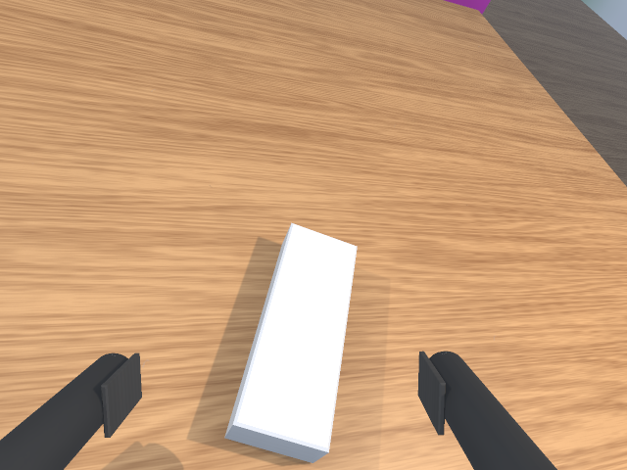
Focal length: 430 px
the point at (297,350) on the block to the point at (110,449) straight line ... 9.3 cm
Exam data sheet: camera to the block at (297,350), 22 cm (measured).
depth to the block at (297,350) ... 22 cm
